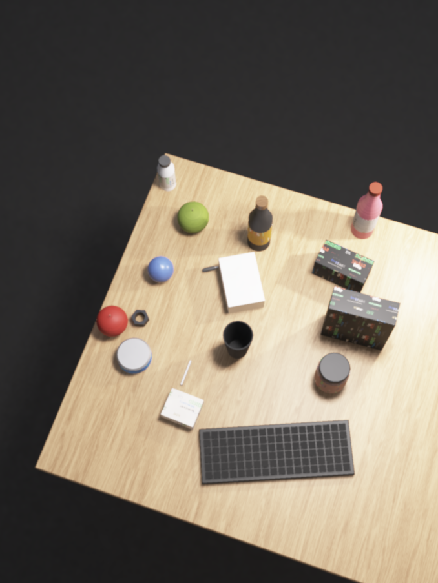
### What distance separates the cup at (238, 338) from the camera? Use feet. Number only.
7.2

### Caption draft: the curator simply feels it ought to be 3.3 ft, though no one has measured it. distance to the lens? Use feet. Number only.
7.2

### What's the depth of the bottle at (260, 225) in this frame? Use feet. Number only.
7.1

